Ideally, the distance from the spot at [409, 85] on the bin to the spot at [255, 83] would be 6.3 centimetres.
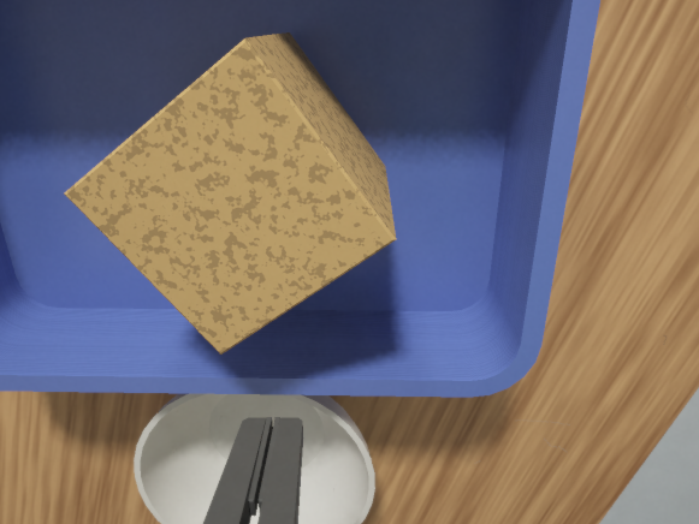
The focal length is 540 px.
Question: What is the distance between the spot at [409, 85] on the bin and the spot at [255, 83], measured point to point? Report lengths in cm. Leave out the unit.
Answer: 10

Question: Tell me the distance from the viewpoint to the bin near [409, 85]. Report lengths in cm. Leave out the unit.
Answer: 22

